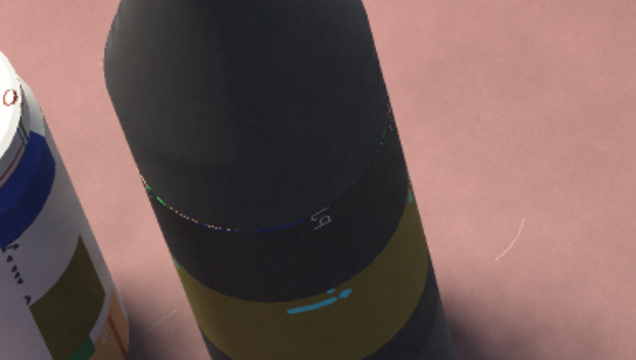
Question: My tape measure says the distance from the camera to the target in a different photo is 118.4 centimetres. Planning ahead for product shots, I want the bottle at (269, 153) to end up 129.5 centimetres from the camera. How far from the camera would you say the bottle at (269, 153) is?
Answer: It's about 93.6 centimetres away.

